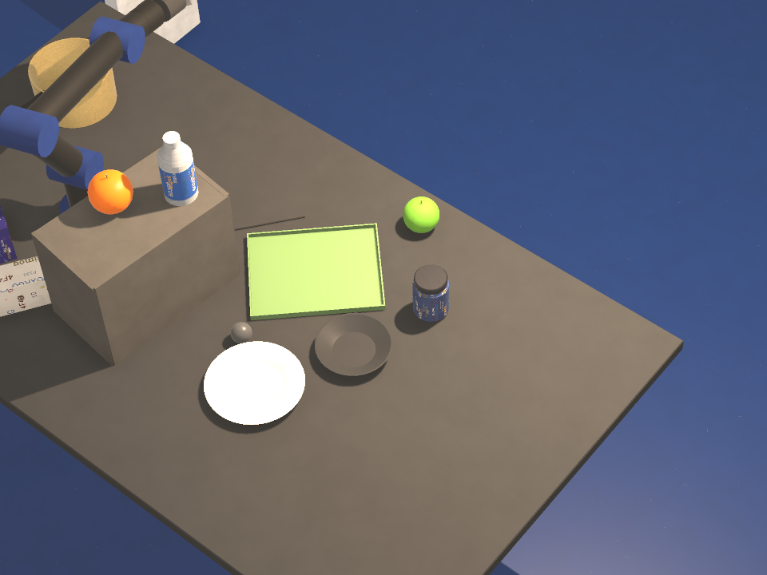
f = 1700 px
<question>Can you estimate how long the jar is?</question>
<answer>About 0.11 m</answer>
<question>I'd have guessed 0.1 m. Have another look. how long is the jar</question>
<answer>About 0.11 m</answer>
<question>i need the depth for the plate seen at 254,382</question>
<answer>About 3.09 m</answer>
